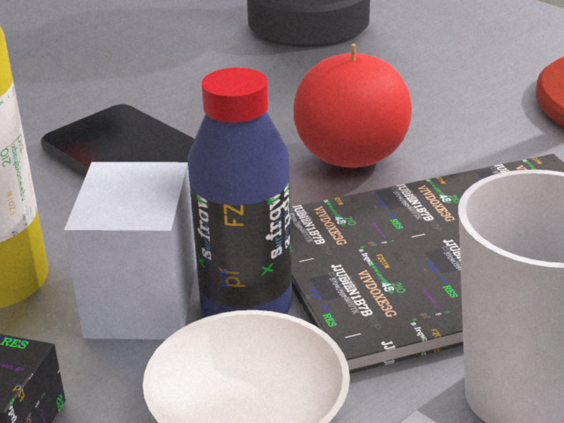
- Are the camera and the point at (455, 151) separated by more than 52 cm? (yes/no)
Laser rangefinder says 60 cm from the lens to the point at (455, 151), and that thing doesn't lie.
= Yes
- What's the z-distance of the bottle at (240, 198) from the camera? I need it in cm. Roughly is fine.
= 42
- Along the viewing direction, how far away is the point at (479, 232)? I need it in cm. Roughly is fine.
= 40
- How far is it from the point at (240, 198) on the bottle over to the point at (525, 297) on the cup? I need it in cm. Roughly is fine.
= 13
